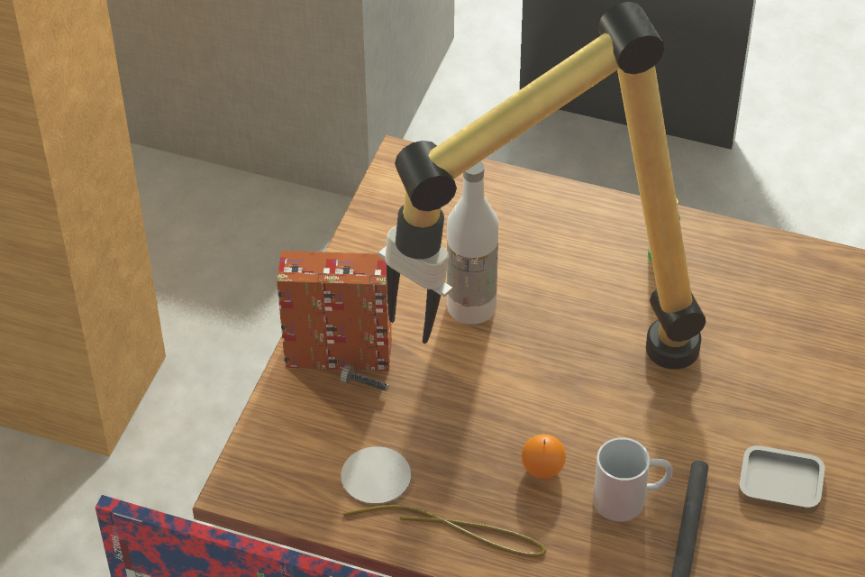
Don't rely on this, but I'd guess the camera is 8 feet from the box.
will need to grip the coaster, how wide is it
0.3 feet
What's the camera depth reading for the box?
9.4 feet
